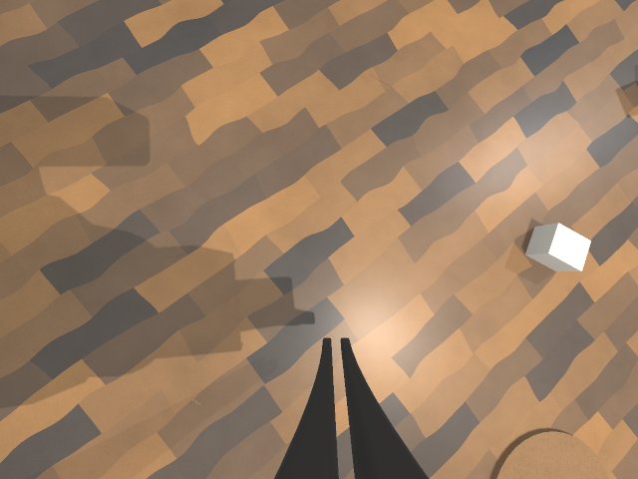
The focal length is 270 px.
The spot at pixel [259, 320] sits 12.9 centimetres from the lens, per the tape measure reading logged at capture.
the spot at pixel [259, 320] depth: 12.9 centimetres.
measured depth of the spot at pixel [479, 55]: 16.4 centimetres.
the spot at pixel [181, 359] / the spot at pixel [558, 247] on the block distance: 19.3 centimetres.
